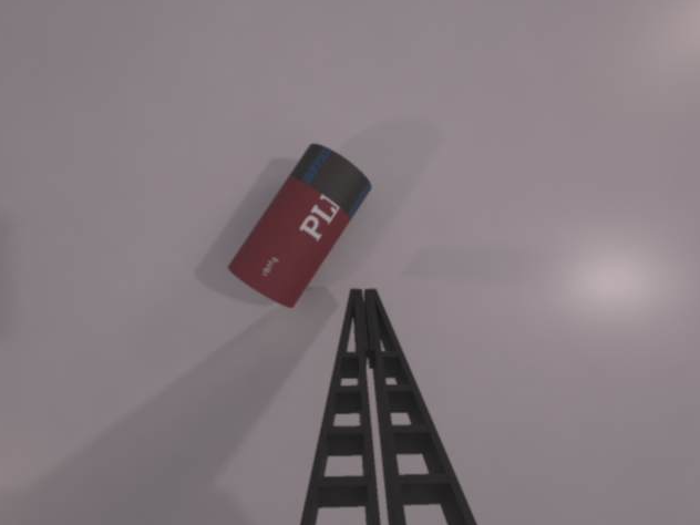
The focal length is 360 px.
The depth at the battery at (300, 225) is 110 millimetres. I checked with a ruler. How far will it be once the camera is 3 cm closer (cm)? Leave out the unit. 8
